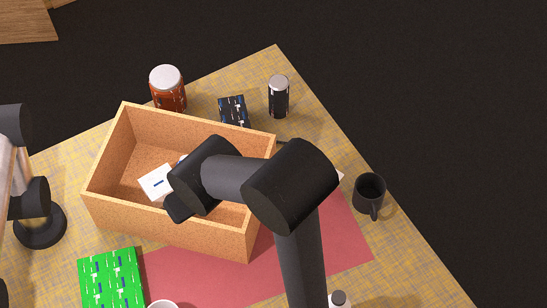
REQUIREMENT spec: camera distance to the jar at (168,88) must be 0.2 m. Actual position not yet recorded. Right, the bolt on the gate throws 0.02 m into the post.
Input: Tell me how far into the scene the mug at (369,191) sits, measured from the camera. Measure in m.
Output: 1.74 m
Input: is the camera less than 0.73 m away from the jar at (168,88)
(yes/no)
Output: No
